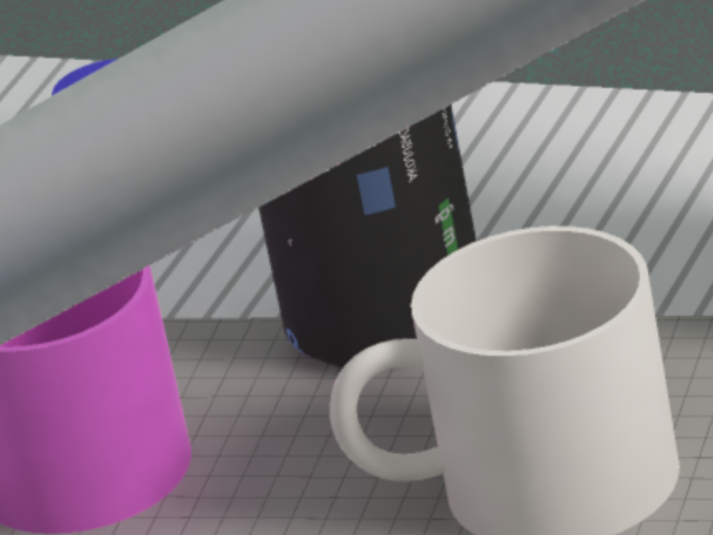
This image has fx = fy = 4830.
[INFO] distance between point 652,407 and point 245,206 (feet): 0.9
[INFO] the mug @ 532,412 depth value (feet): 5.6
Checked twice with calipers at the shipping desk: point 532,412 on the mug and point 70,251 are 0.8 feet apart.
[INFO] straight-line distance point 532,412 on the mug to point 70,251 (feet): 0.8
